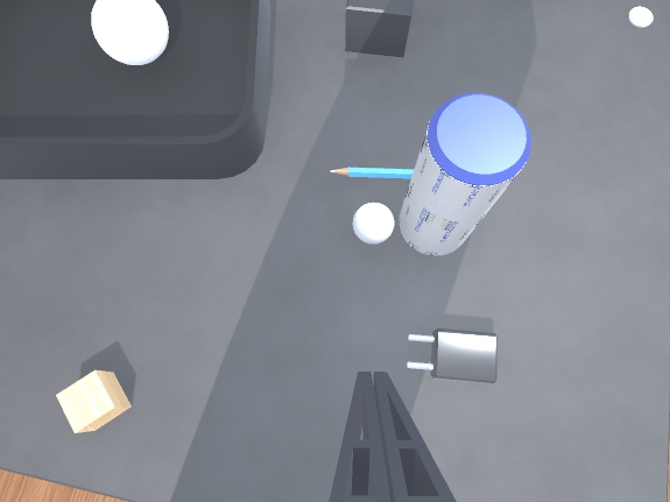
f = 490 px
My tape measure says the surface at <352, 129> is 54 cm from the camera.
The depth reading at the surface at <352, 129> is 54 cm.
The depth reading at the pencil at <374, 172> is 51.3 cm.
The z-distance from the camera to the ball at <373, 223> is 46.5 cm.
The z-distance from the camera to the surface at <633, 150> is 53 cm.
